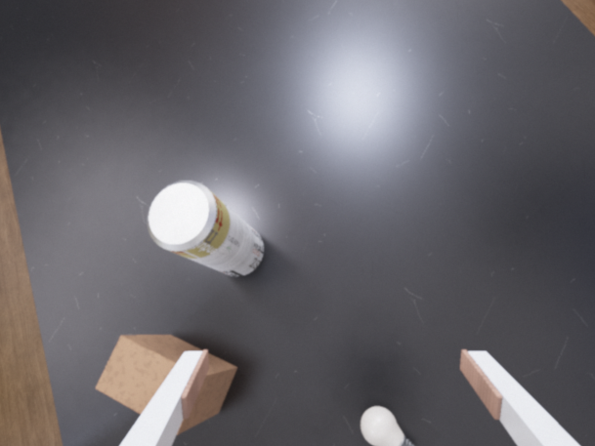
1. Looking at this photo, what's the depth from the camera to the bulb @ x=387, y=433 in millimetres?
In camera coordinates, the bulb @ x=387, y=433 has a depth of 300 millimetres.
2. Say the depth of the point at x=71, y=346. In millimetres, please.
The distance between the lens and the point at x=71, y=346 is 399 millimetres.
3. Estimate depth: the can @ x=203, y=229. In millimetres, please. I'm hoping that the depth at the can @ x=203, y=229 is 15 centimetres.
The can @ x=203, y=229 is at a depth of 262 millimetres.
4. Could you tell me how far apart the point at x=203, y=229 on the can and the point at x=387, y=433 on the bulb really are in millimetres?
The vector from the point at x=203, y=229 on the can to the point at x=387, y=433 on the bulb has a length of 215 millimetres.
